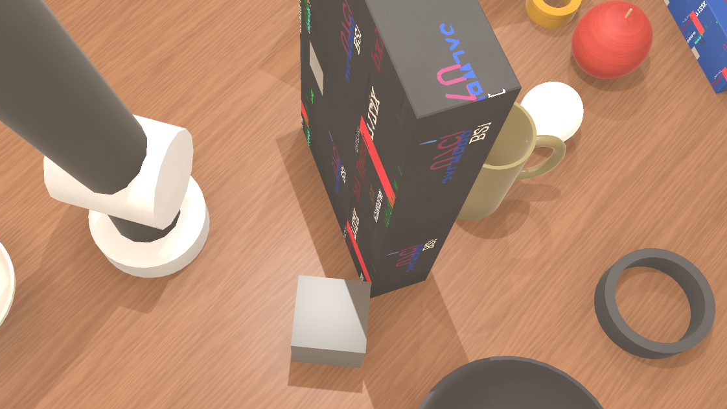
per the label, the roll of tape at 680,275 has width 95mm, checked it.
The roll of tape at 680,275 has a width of 95mm.
